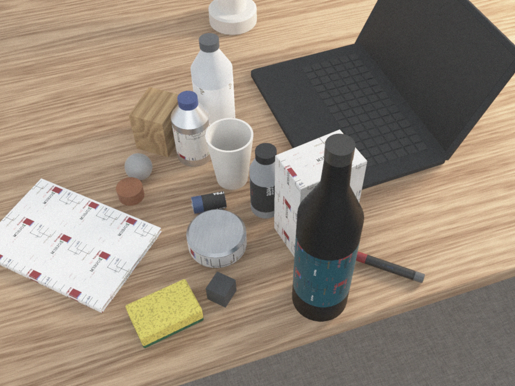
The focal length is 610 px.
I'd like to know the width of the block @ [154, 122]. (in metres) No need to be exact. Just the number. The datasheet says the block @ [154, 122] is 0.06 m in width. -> 0.06
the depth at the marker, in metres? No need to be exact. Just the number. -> 0.8
